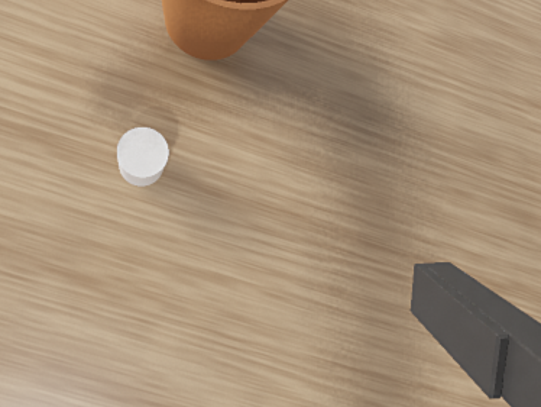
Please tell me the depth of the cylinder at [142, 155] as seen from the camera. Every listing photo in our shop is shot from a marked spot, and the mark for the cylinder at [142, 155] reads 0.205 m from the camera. It's 0.205 m, as stated.
